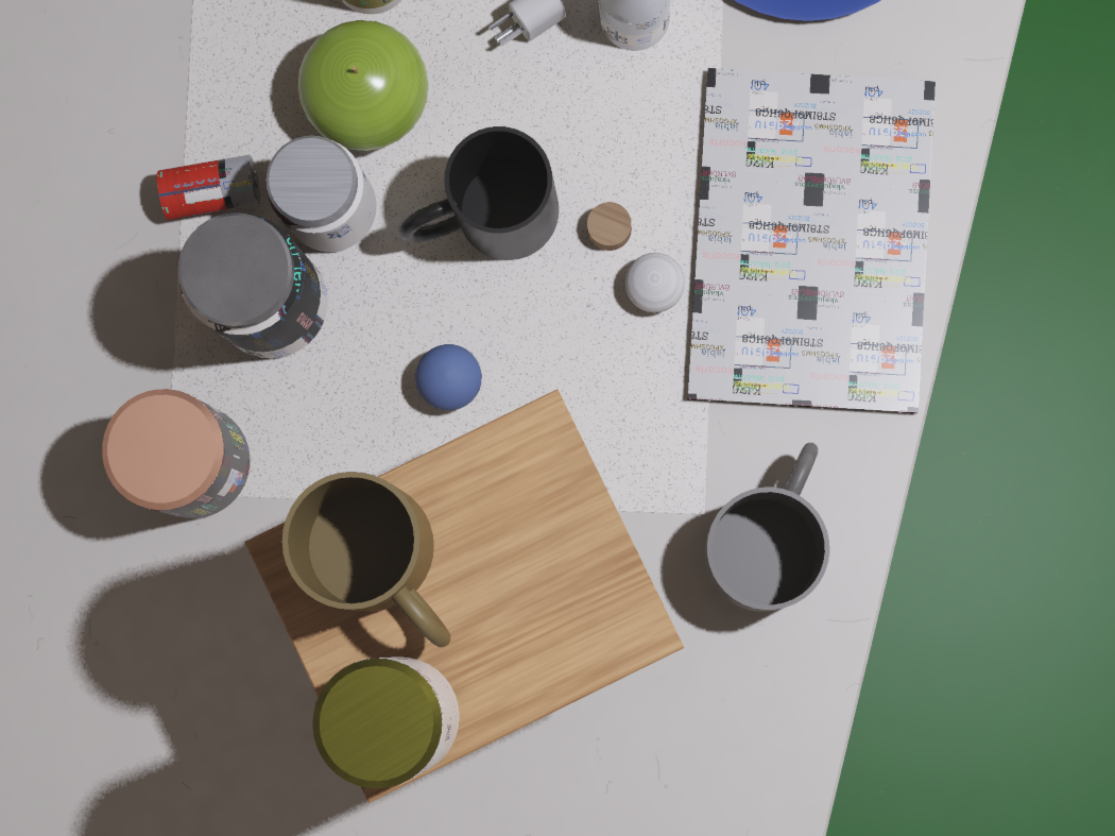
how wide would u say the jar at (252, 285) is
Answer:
~7 cm
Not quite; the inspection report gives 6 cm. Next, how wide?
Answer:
6 cm
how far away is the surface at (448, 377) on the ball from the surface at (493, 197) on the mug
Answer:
~11 cm
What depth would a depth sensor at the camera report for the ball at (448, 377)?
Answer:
~135 cm
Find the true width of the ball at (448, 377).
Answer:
~3 cm
